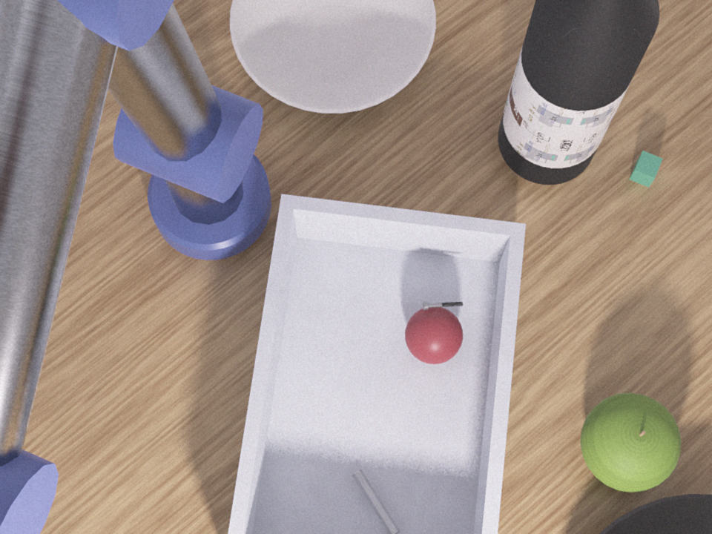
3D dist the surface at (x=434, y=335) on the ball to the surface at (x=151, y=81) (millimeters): 354
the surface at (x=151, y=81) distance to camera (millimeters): 712
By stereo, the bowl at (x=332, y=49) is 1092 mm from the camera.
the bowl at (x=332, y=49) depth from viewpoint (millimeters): 1092
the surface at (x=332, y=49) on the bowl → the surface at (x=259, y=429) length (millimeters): 372
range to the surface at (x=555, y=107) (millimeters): 914
